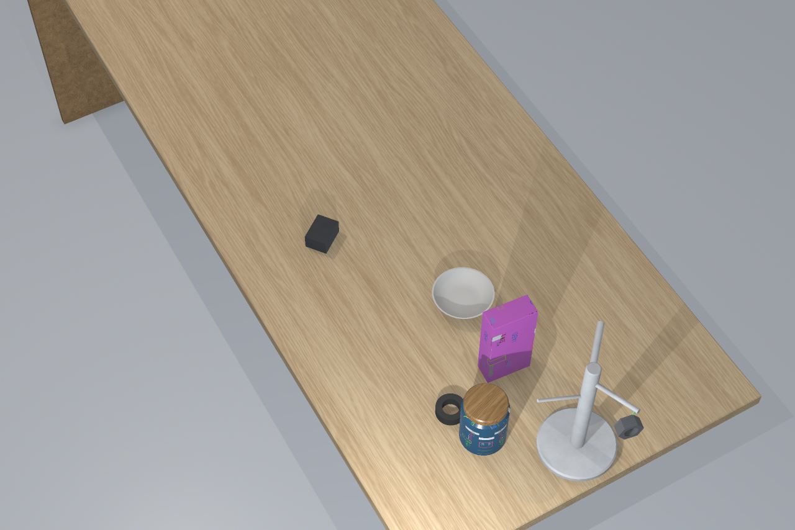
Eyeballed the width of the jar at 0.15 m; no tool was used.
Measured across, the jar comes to 0.08 m.
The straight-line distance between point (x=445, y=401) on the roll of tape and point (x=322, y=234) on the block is 0.43 m.
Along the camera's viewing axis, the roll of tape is 2.51 m out.
